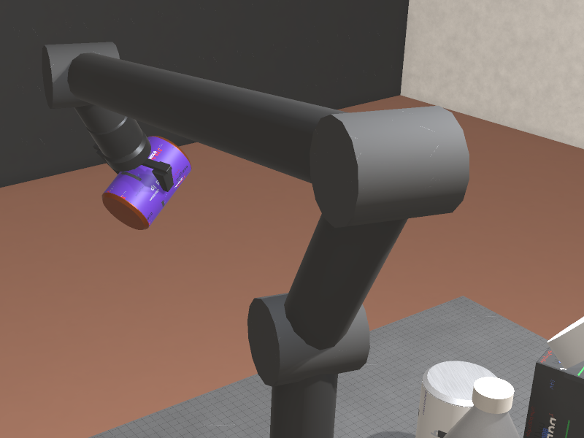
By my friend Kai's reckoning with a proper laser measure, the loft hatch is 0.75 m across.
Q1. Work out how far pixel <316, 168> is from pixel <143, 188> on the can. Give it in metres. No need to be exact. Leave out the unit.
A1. 0.62

